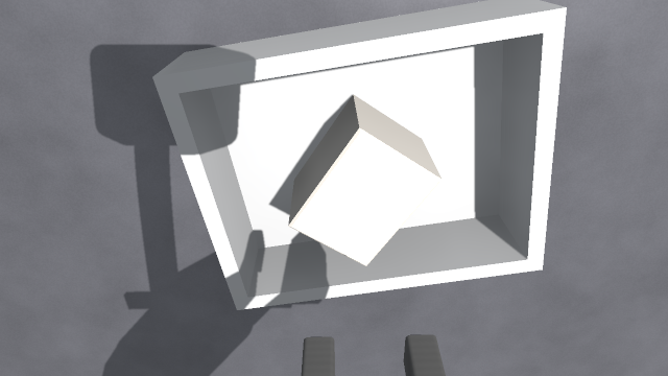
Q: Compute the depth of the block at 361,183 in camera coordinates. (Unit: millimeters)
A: The block at 361,183 sits about 166 mm away.
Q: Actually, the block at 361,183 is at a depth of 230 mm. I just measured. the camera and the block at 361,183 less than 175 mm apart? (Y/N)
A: N.
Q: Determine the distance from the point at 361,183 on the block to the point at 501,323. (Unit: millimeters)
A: Straight line: 220 mm.
